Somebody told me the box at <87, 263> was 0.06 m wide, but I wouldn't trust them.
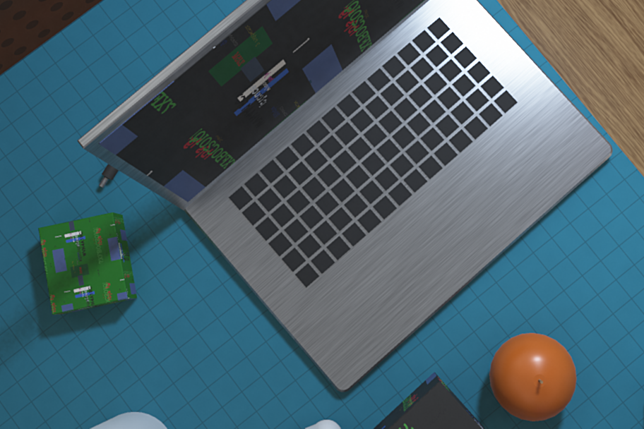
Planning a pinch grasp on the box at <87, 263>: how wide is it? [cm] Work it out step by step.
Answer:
Distance ≈ 78.1 cm
Endpoints: (45, 270), (129, 255)
Size in the image = √((129 − 45)² + (270 − 255)²) = 85 px
Focal length ≈ 860 px
True size = distance × size in the image ÷ focal length = 78.1 × 85 ÷ 860 = 7.7 cm
